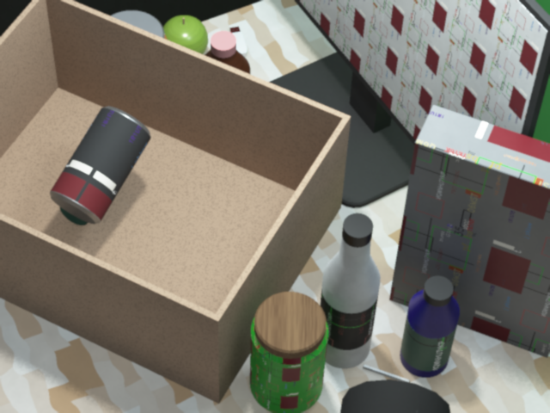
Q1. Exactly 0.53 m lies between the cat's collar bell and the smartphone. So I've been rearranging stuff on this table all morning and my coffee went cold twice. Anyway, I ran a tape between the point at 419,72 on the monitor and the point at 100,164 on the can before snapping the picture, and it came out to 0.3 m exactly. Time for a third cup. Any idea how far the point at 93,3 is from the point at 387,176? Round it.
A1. 0.5 m.

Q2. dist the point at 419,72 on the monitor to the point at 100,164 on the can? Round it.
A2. 0.3 m.

